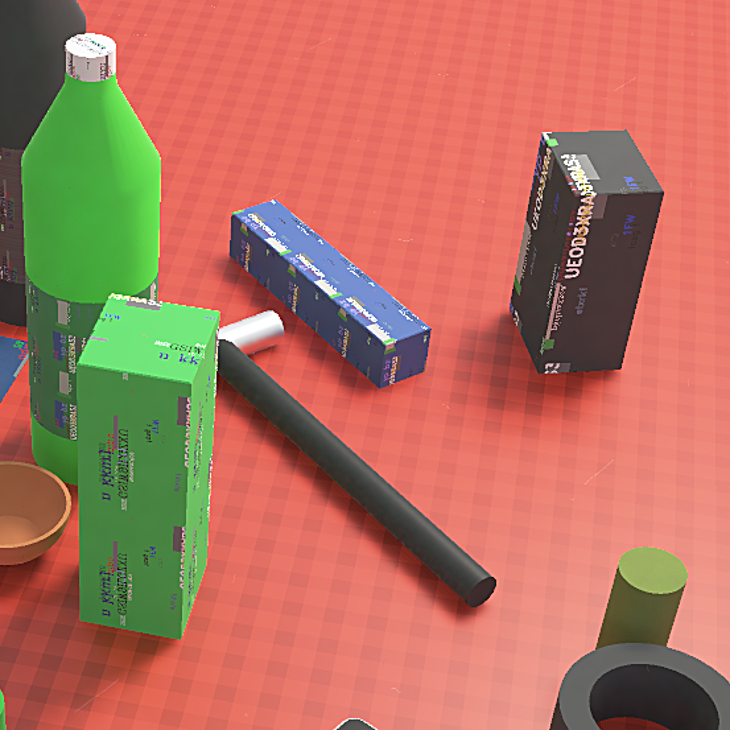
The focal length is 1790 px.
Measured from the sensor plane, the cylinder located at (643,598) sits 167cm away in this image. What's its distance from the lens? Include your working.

Depth = 167.0 cm (given)
No estimate is needed, so the answer is 167.0 cm.
